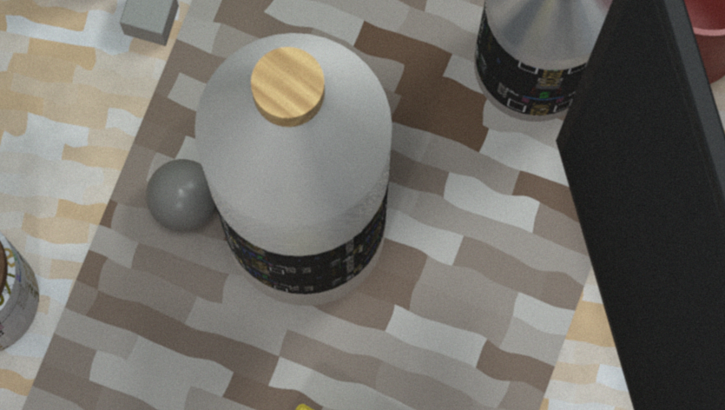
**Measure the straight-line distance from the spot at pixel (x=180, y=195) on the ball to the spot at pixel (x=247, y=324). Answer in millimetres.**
83

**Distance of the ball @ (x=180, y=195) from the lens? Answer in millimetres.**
1112

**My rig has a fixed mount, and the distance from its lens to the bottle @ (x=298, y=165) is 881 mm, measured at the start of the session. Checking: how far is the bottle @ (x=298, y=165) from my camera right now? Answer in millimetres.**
881

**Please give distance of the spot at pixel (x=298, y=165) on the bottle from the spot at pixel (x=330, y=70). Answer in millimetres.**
43

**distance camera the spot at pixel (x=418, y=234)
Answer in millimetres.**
1147

